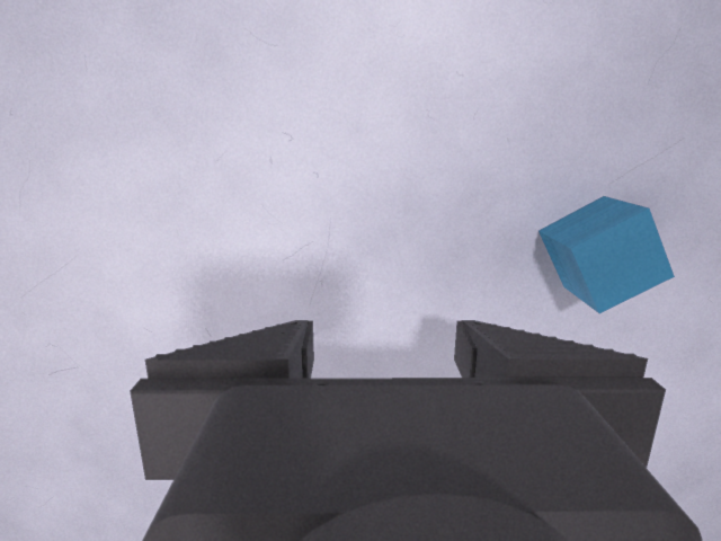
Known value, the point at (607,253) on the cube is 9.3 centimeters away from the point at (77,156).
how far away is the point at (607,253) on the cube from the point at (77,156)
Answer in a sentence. The answer is 9.3 centimeters.
